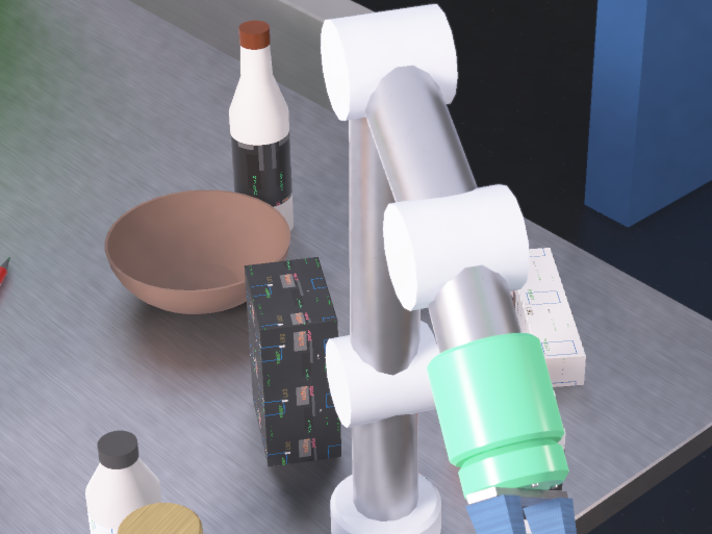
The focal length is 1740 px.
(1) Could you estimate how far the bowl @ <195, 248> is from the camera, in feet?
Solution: 5.9
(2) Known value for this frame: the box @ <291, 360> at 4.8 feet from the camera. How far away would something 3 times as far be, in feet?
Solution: 14.4
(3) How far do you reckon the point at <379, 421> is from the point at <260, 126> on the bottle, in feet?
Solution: 1.6
